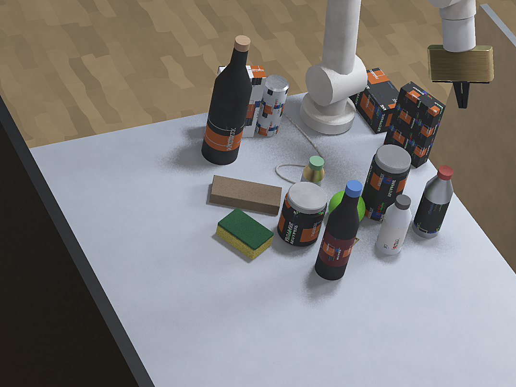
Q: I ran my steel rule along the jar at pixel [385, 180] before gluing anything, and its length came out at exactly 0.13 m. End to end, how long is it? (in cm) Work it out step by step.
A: Actual size = 13.0 cm (from the question)
So the length is 13.0 cm.
